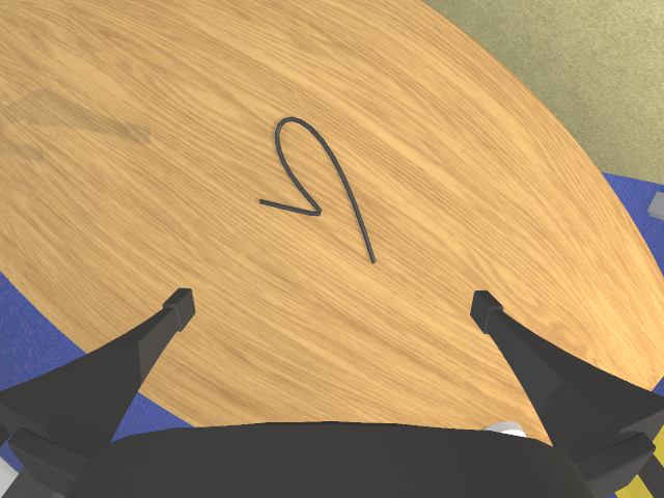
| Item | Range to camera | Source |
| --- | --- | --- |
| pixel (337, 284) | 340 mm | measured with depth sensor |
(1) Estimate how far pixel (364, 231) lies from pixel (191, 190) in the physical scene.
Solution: Approx. 181 mm.
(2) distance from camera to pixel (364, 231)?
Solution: Approx. 318 mm.
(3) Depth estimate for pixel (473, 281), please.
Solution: Approx. 336 mm.
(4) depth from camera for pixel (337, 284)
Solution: 340 mm.
